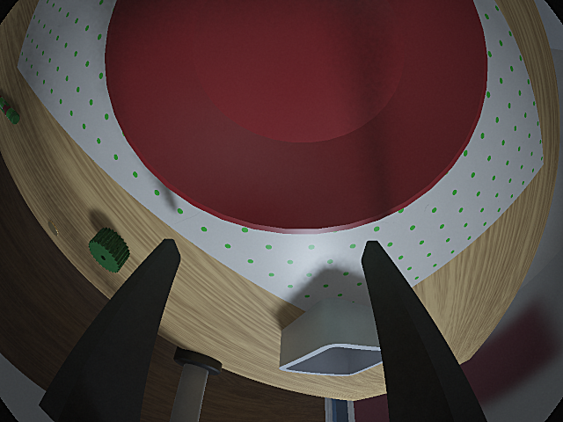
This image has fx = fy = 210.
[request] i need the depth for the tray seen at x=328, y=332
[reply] 0.137 metres.
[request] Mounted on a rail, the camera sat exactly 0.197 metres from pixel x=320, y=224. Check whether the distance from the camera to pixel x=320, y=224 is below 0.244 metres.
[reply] Yes.
